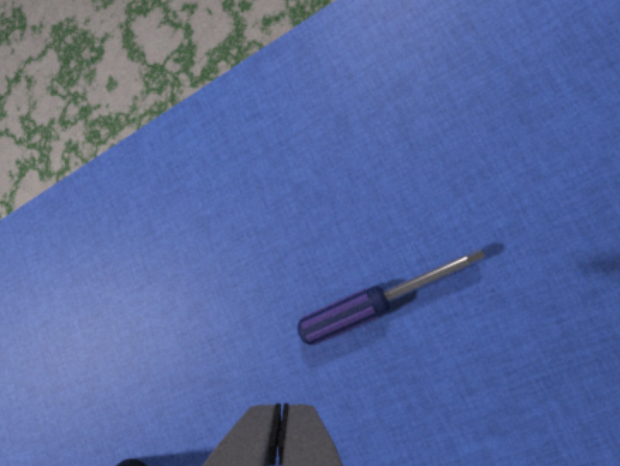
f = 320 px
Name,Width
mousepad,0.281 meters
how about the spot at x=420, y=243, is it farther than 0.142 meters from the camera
yes

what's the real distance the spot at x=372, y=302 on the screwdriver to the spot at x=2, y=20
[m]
About 2.389 meters.

